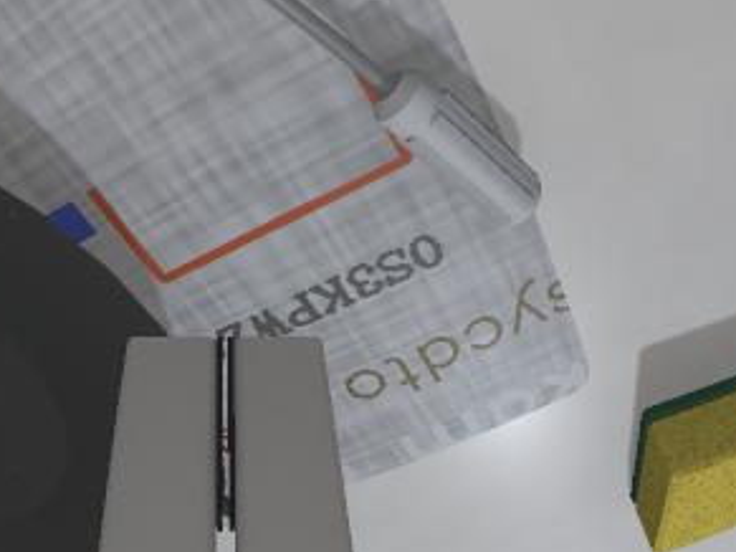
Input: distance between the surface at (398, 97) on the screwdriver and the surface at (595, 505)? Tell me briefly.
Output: Close to 21.3 centimeters.
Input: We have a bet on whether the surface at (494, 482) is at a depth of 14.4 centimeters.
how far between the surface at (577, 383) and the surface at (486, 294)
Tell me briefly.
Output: Around 5.7 centimeters.
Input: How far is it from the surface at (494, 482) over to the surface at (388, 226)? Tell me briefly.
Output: 12.7 centimeters or so.
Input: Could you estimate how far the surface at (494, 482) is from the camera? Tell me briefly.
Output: About 26 centimeters.
